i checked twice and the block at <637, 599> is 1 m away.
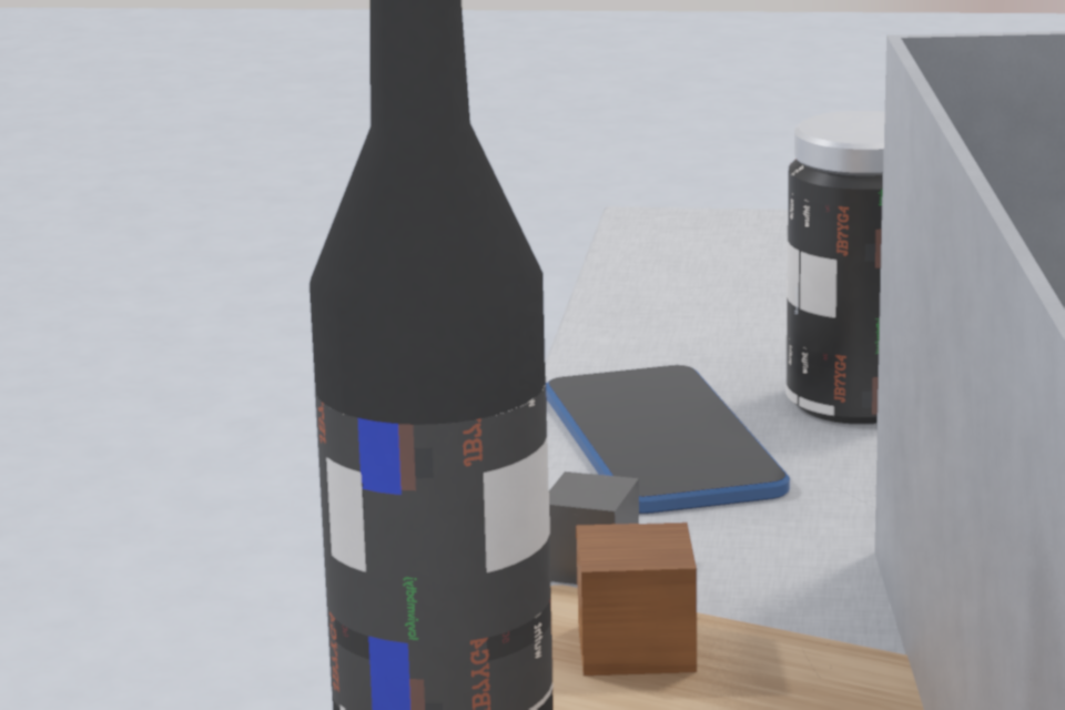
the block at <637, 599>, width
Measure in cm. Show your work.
Distance = 100.0 cm (from the question)
Opposite edges: (579, 600), (696, 597)
Size in pixels = √((696 − 579)² + (600 − 597)²) = 117 px
Focal length ≈ 2590 px
Actual size = distance × size in pixels ÷ focal length = 100.0 × 117 ÷ 2590 = 4.5 cm
